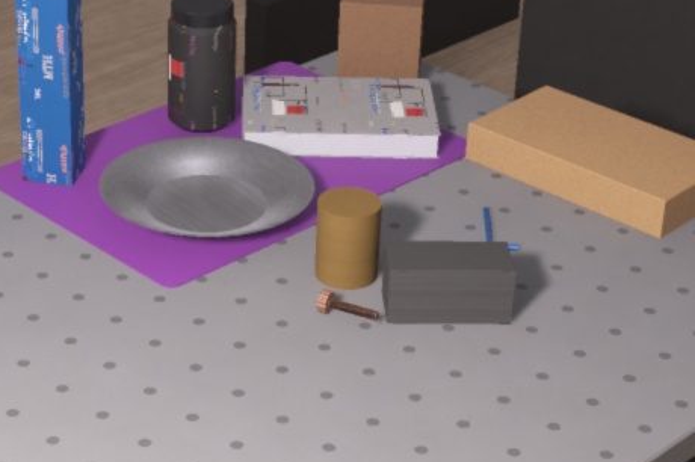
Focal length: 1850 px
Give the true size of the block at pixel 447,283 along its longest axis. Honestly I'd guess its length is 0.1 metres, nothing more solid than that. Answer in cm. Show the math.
Distance ≈ 143.6 cm
Opposite edges: (382, 281), (514, 283)
Span in the image = √((514 - 382)² + (283 - 281)²) = 132 px
Real span = distance · span in the image / focal length = 143.6 · 132 / 1850 = 10.2 cm
